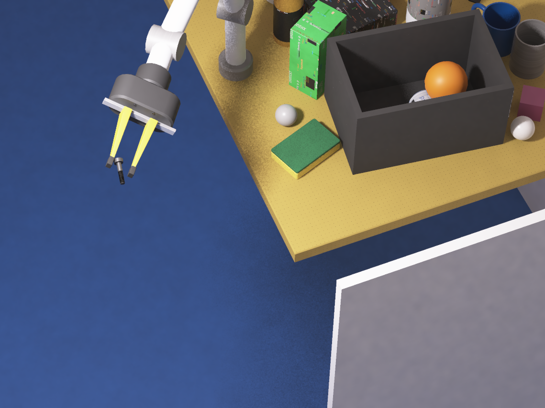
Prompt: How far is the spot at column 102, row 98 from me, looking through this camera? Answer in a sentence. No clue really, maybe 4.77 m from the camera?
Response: I'd say 4.46 m.

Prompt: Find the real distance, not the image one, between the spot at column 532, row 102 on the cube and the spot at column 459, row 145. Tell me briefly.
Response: Roughly 0.17 m in a straight line.

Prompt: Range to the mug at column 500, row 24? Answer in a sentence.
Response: I'd estimate 3.36 m.

